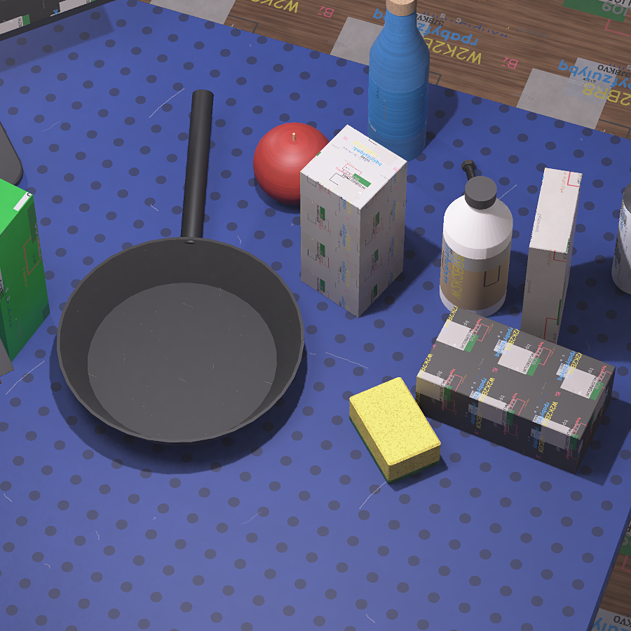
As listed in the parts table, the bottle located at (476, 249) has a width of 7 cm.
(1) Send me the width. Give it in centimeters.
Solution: 7
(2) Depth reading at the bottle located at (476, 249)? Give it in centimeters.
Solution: 280
